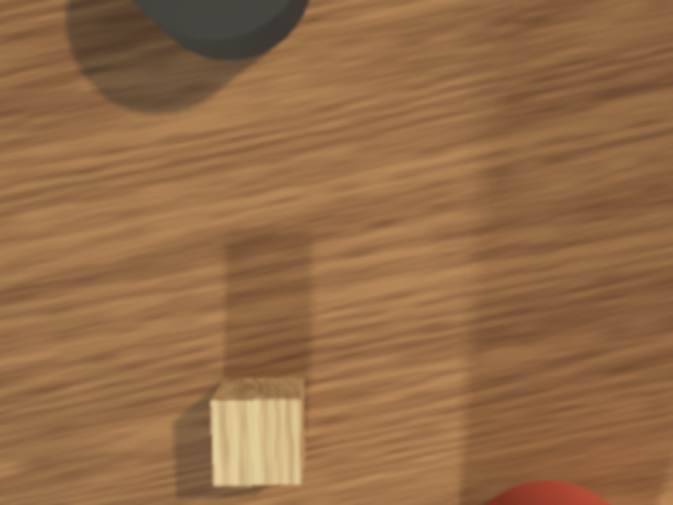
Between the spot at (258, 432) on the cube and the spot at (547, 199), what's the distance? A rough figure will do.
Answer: Around 0.11 m, point to point.
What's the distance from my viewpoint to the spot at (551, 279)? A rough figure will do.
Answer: The spot at (551, 279) sits about 0.23 m away.
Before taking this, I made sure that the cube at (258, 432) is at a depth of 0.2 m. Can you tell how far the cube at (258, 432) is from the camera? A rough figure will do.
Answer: It's 0.2 m, as stated.
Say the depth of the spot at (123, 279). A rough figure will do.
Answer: 0.22 m from the camera.
